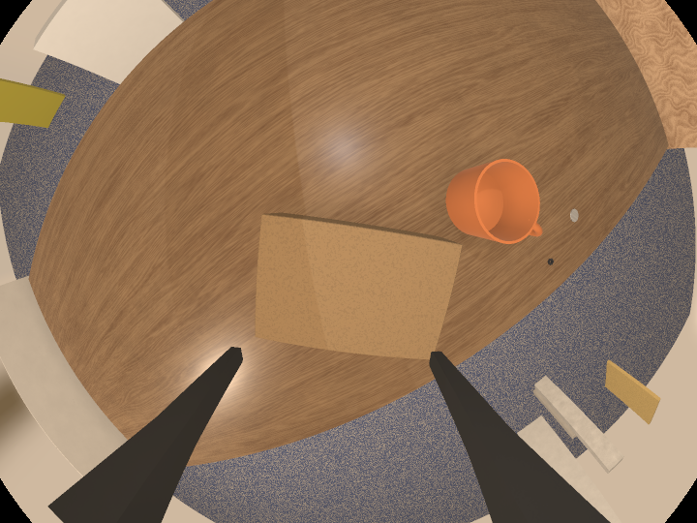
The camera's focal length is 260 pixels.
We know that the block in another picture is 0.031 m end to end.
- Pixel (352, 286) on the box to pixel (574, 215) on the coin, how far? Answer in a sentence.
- A string stretched from pixel (352, 286) on the box to pixel (574, 215) on the coin would measure 0.389 m.
